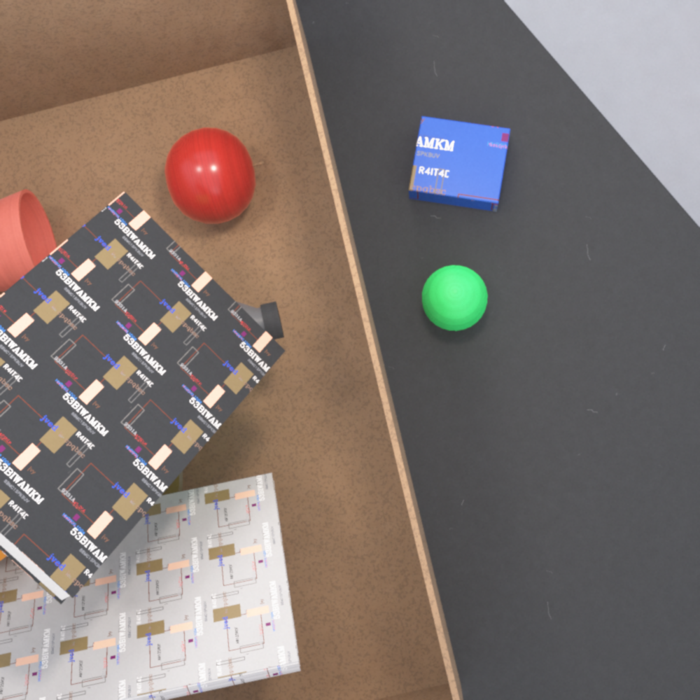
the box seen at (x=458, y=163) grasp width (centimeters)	7.9
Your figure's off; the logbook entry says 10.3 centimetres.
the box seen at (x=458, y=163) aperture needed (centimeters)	10.3
